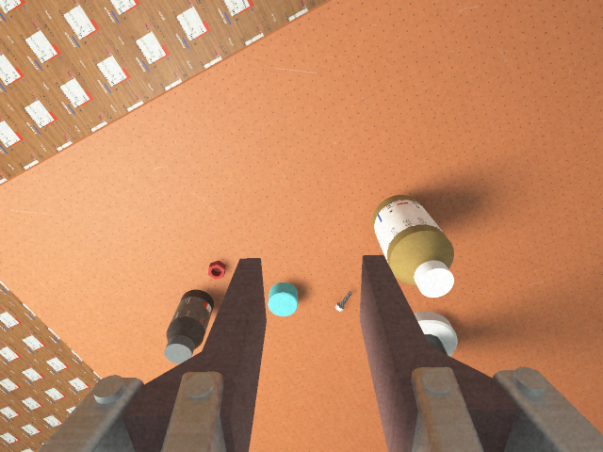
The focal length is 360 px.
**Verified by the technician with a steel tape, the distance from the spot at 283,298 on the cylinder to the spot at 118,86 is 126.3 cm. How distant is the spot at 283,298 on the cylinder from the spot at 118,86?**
126.3 cm.

